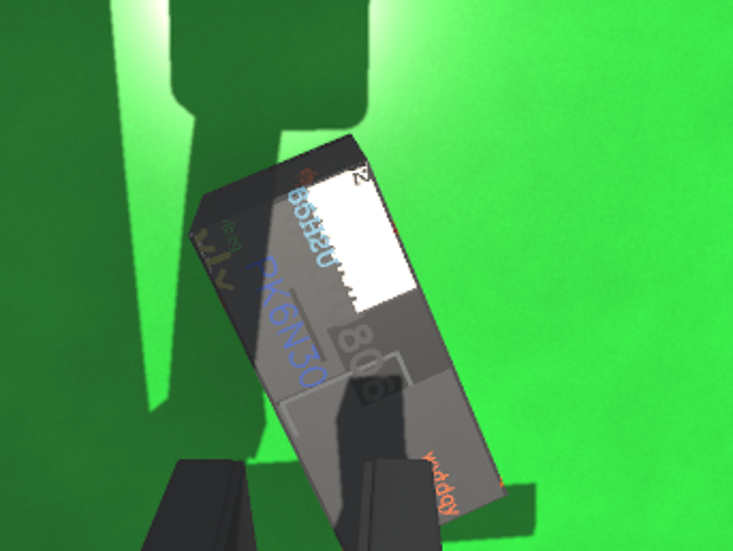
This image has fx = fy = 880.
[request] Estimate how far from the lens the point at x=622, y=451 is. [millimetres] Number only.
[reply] 210
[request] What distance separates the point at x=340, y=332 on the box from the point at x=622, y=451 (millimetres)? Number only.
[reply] 90
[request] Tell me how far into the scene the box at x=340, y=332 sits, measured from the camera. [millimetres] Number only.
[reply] 156
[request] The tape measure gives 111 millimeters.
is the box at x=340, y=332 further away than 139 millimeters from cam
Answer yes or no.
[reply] no
